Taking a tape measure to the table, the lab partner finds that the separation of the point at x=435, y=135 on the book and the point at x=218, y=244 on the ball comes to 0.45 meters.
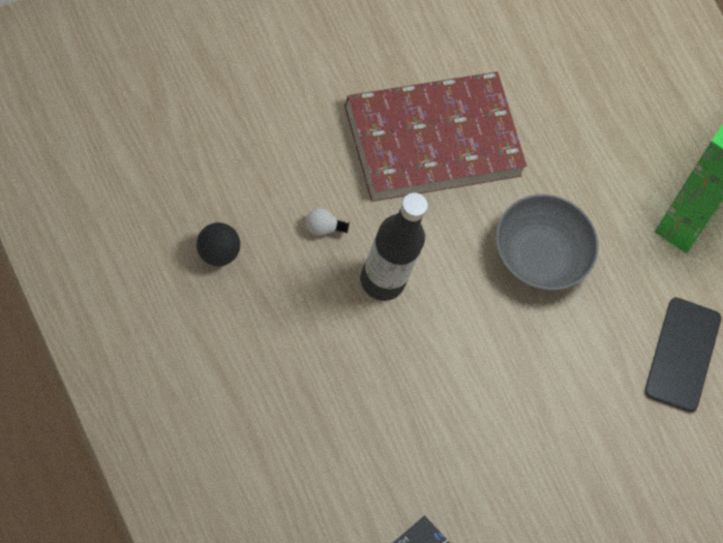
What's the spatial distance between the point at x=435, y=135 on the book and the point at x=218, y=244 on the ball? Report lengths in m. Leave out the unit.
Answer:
0.45
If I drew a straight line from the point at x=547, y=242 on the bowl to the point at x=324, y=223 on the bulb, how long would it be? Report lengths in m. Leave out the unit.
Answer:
0.4
